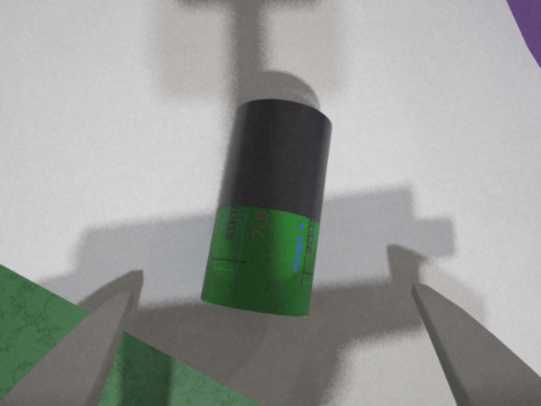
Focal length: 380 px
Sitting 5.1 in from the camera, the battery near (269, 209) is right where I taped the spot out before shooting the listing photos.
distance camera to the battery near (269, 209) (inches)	5.1
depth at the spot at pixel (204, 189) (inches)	6.6
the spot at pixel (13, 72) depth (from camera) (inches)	6.5
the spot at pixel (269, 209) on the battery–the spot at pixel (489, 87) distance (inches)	6.1
